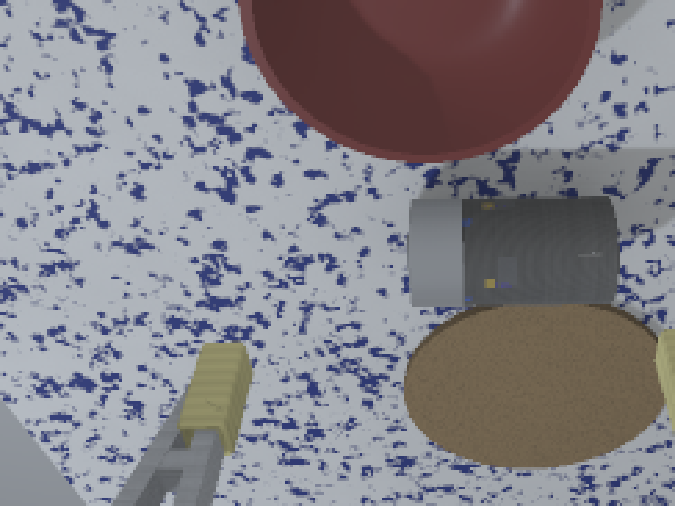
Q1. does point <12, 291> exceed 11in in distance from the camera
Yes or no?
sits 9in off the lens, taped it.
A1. No

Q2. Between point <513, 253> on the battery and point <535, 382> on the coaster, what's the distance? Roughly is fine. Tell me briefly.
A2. 3in

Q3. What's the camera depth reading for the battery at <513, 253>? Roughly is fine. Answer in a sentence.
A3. That's 7in.

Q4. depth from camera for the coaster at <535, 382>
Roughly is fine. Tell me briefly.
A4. 9in.

